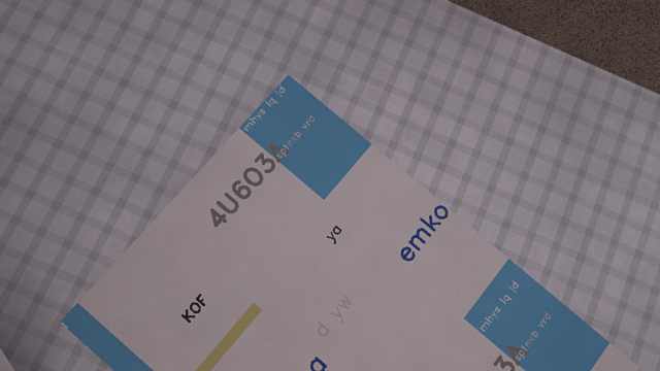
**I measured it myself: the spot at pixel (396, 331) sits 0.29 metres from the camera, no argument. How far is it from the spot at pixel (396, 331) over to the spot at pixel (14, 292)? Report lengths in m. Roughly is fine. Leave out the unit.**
0.23

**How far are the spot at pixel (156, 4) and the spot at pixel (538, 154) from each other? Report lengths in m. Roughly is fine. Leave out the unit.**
0.28

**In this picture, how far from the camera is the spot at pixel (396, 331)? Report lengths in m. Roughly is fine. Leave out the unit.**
0.29

